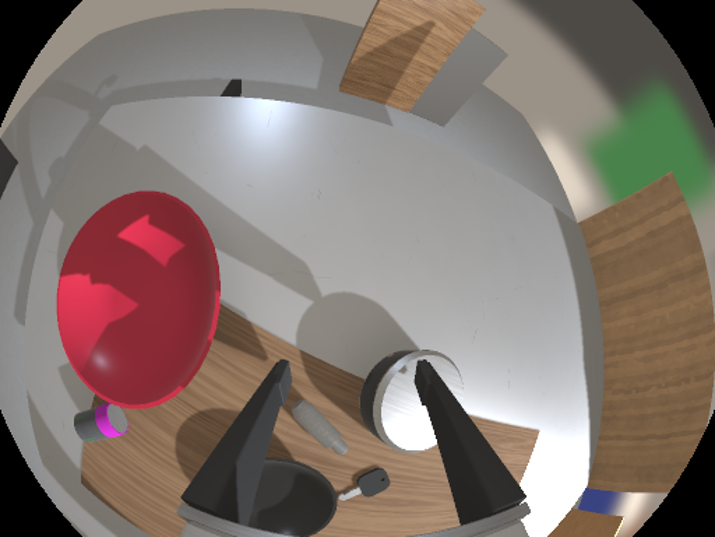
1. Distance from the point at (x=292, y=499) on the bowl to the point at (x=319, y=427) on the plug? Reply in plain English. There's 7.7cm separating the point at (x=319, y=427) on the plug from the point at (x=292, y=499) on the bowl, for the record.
The direct distance between the point at (x=319, y=427) on the plug and the point at (x=292, y=499) on the bowl works out to 7.7cm.
